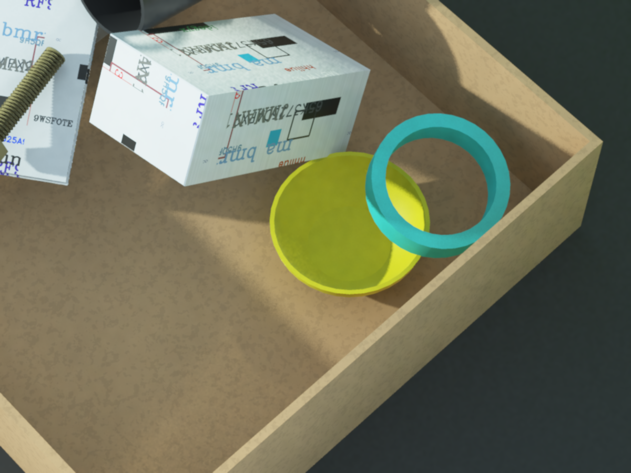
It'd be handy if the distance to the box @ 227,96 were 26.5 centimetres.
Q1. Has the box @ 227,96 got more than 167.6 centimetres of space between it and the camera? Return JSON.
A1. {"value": false}

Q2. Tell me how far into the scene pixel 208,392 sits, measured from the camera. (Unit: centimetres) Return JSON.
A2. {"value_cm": 130}

